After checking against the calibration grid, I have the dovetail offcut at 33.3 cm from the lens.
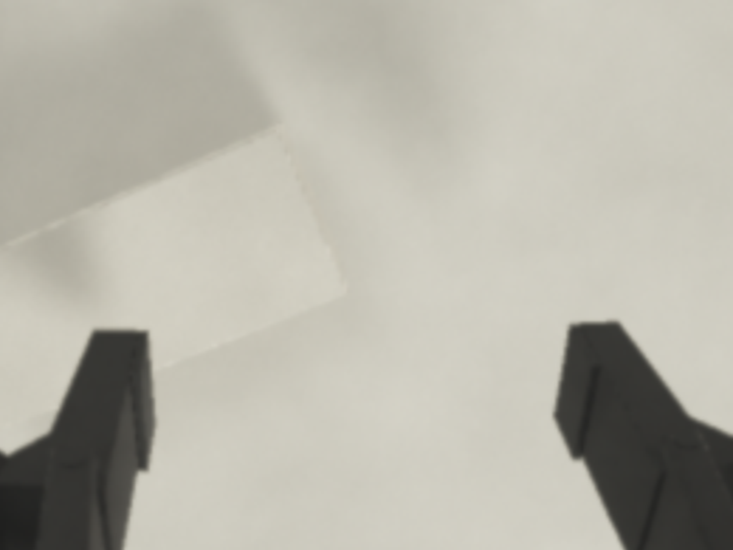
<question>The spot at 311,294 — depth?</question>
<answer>approximately 20.2 cm</answer>
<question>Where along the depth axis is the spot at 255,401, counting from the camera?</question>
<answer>approximately 24.3 cm</answer>
